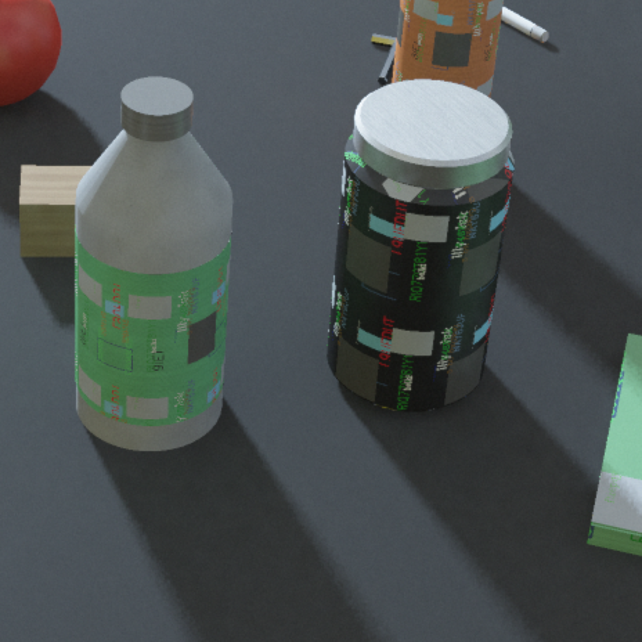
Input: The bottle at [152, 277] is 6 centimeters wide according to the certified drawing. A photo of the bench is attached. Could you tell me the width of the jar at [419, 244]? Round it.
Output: 7 centimeters.
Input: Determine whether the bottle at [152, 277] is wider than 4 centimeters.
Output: Yes.
